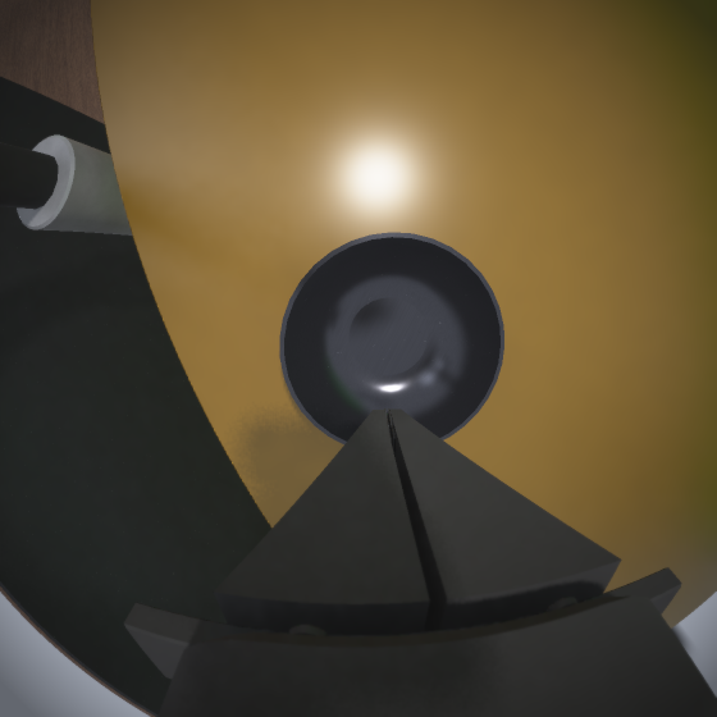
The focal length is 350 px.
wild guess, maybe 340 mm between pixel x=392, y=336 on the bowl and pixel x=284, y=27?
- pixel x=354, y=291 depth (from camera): 245 mm
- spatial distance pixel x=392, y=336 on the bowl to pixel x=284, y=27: 275 mm
